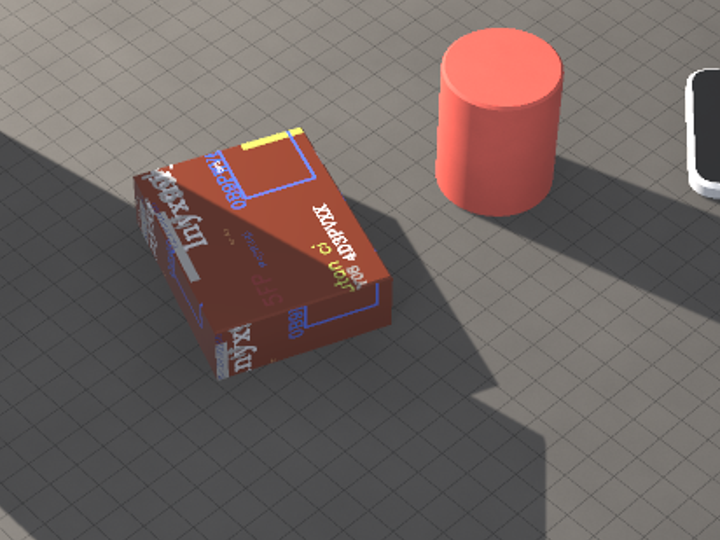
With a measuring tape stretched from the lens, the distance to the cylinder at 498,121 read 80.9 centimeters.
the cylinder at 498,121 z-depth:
80.9 centimeters
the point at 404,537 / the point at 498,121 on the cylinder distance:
16 centimeters
